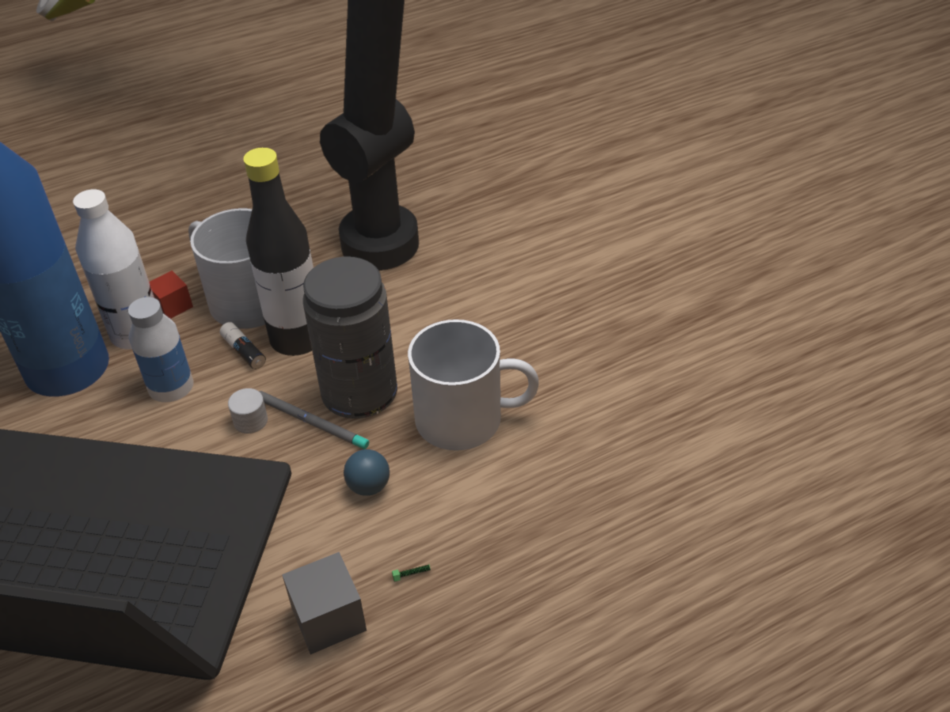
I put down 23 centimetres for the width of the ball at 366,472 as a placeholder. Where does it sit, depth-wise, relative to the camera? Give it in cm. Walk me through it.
Actual size ≈ 4.2 cm
Edges: (350, 489), (383, 456)
Size in pixels = √((383 - 350)² + (489 - 456)²) = 47 px
Focal length ≈ 1060 px
Depth = focal length × actual size / size in pixels = 1060 × 4.2 / 47 = 94.7 cm
